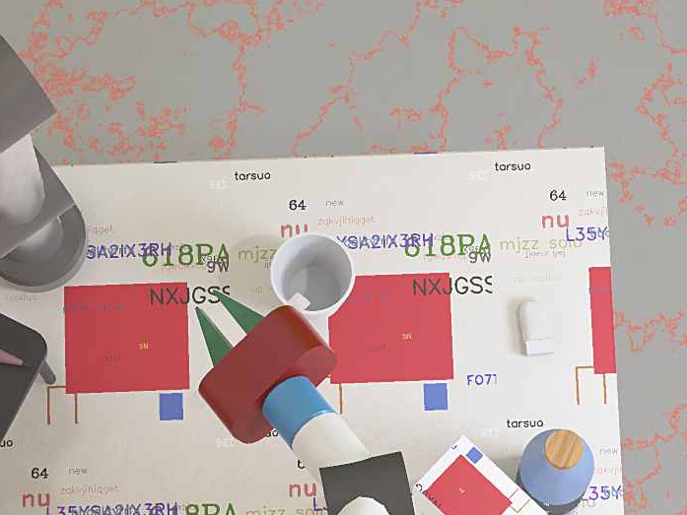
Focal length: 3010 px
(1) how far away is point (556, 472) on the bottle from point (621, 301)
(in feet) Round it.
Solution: 3
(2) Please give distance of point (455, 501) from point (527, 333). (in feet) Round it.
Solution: 1
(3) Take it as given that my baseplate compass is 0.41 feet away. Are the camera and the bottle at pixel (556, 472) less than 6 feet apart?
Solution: No
